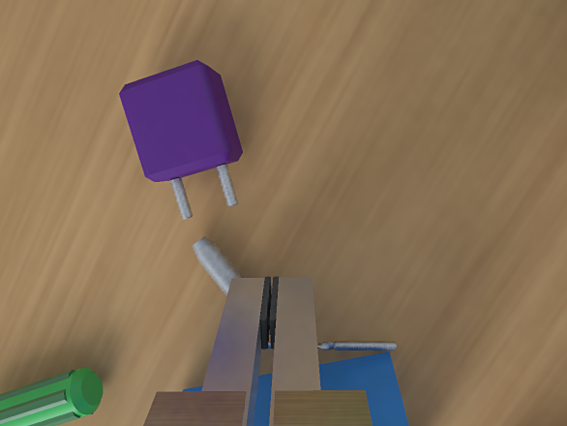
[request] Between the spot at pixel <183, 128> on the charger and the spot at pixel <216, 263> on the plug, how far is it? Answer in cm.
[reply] 5.4 cm
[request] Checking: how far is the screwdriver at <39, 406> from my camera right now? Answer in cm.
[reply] 17.3 cm
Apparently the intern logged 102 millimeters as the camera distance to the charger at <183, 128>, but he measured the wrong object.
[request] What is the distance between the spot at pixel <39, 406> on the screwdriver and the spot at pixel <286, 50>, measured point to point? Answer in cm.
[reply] 17.4 cm
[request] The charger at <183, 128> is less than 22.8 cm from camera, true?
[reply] yep
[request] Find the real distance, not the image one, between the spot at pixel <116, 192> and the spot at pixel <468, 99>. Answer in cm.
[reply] 14.5 cm
